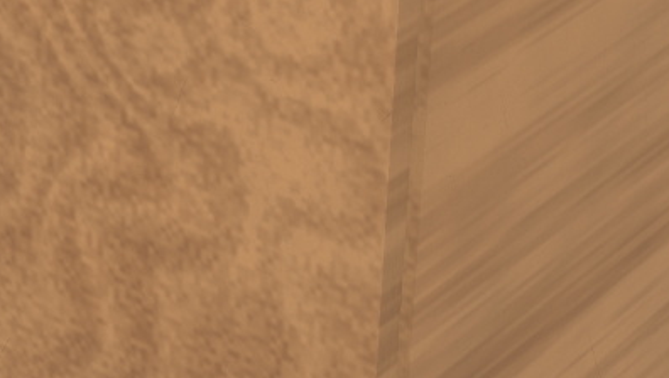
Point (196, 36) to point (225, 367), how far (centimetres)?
roughly 8.5 cm
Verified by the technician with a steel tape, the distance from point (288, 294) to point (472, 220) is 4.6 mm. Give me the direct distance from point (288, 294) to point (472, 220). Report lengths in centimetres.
It looks closer to 4.6 cm, so I'd double-check that 4.6 mm.
